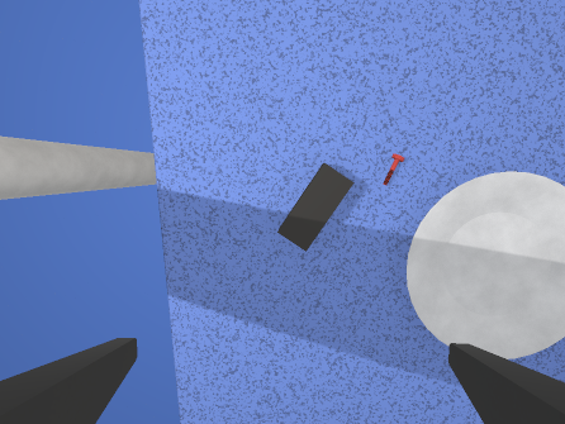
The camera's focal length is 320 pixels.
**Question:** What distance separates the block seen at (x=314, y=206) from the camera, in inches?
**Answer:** 14.5

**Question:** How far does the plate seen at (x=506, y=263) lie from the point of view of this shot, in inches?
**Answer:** 15.4

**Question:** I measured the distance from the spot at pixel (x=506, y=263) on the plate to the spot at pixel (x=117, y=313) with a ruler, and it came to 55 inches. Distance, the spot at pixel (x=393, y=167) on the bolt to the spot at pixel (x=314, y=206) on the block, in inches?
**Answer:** 4.2

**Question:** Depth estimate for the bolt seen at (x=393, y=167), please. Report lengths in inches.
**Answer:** 15

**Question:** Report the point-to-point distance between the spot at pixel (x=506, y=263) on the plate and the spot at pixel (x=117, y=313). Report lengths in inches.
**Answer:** 55

